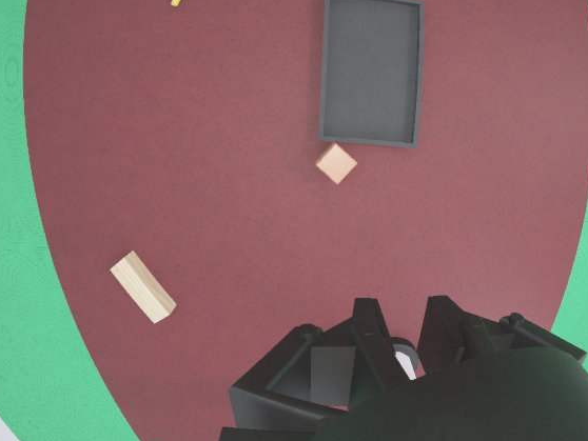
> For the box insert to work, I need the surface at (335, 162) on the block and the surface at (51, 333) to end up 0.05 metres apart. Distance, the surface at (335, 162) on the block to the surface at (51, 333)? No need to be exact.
2.22 metres
